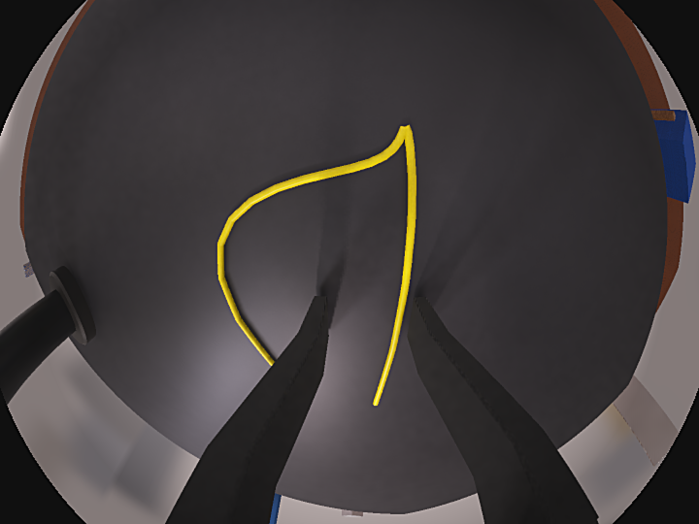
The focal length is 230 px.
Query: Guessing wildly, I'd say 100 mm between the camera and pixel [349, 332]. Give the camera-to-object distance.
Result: 112 mm
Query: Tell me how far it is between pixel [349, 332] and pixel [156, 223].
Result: 119 mm
